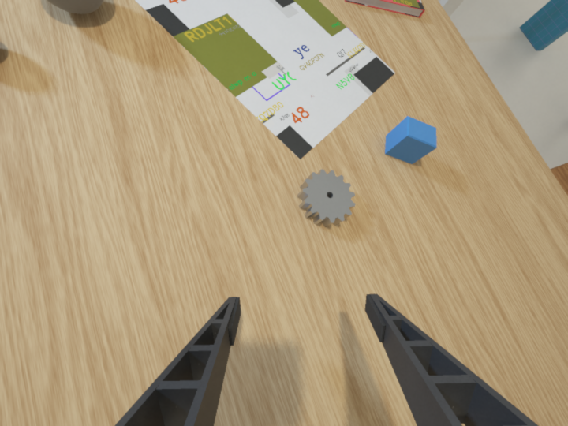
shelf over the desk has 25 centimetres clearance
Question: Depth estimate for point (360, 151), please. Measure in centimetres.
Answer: About 27.2 cm.

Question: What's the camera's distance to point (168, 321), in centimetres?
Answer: About 17.3 cm.

